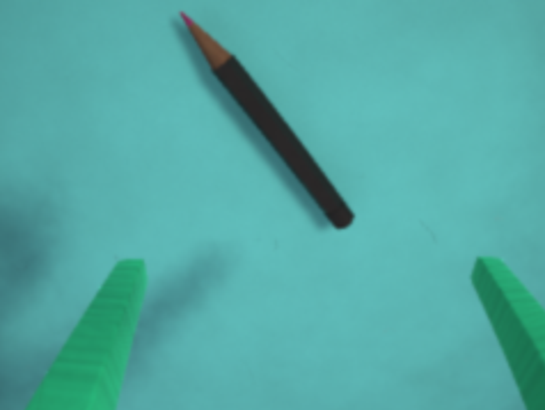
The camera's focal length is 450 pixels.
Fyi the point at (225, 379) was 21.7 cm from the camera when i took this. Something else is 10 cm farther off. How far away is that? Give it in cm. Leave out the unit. 31.7
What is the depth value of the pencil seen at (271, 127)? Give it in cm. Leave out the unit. 13.9
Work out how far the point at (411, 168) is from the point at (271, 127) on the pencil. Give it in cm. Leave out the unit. 5.4
